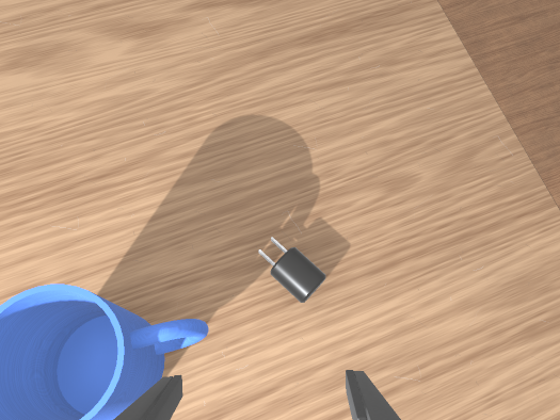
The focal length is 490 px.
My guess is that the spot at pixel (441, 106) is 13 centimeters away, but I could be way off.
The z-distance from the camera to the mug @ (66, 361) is 33.7 centimeters.
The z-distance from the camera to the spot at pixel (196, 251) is 36.8 centimeters.
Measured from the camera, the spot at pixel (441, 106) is 41.5 centimeters away.
